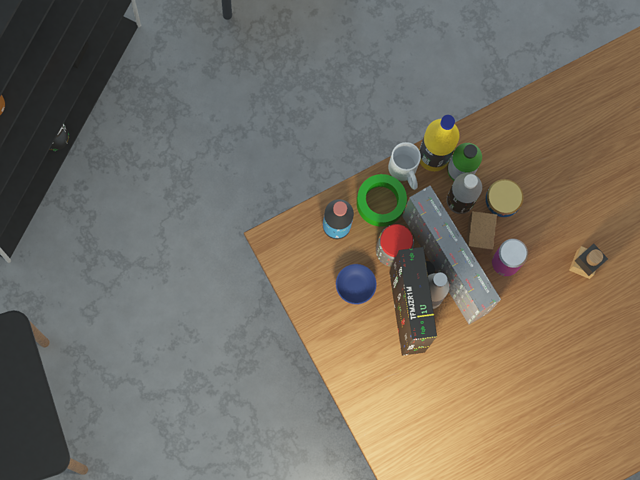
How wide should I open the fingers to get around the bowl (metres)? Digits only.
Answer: 0.09
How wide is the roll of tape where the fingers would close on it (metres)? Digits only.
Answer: 0.11
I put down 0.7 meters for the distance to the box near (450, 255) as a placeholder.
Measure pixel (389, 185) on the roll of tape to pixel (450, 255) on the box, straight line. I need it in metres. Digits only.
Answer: 0.28
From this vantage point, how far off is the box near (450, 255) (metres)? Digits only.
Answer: 3.49
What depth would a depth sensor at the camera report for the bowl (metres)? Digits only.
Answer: 3.67
